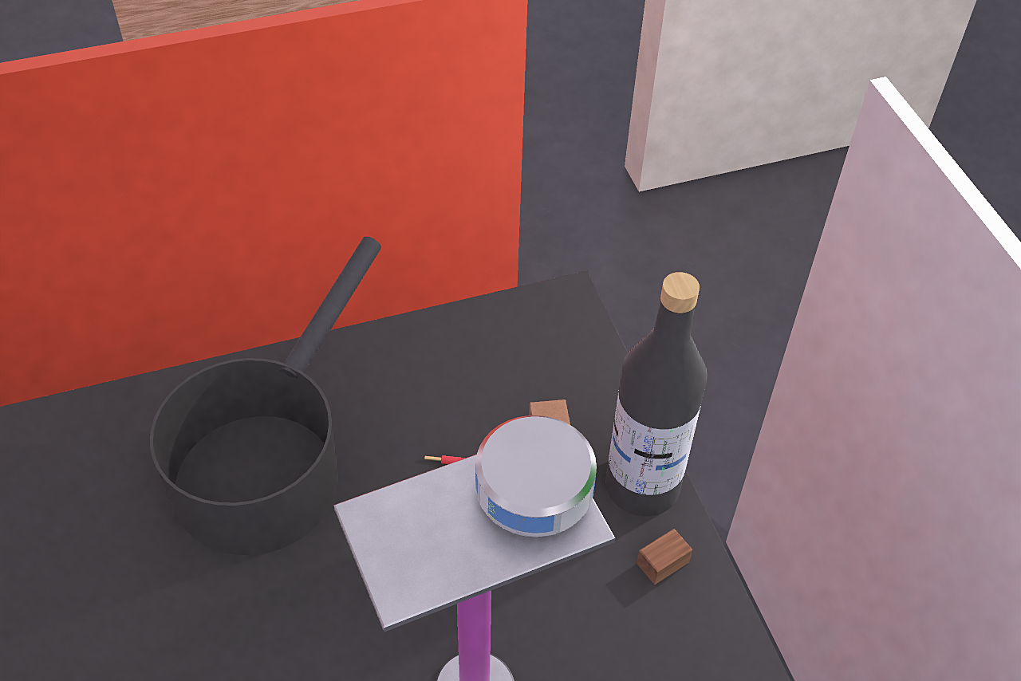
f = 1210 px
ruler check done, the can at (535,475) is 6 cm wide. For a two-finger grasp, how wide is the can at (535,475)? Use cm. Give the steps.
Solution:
Physical size ≈ 6.0 cm, as given
There's nothing to calculate: the width is 6.0 cm.
